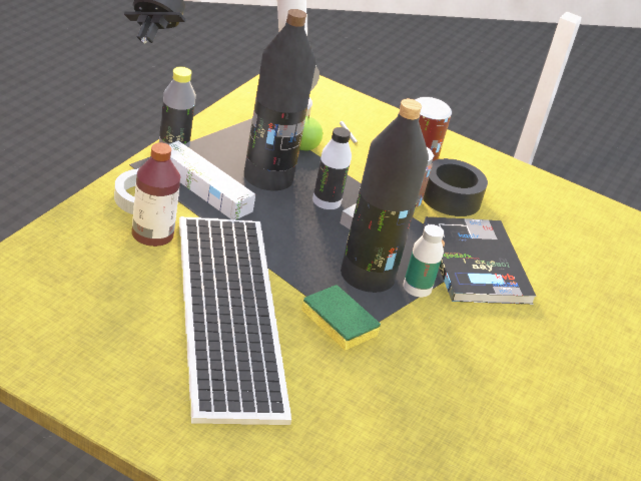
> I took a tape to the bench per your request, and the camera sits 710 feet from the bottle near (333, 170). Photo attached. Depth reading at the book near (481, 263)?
5.8 feet
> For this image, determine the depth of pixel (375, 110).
7 feet
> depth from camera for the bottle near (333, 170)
Roughly 5.9 feet. The 710 feet figure must have the wrong number or unit.
